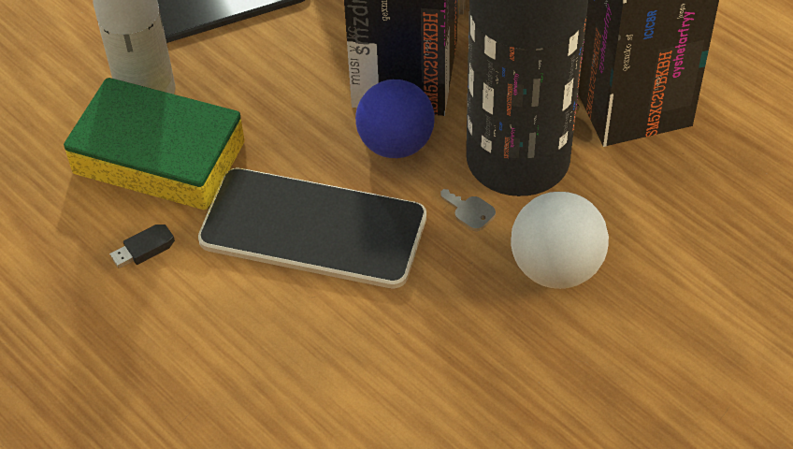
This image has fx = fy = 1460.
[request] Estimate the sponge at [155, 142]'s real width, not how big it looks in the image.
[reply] Around 0.077 m
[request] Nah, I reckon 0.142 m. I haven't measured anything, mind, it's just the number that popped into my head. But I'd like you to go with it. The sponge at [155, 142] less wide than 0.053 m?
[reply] No
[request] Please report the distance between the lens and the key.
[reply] Around 1.031 m
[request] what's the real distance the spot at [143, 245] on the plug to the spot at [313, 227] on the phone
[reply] Around 0.118 m
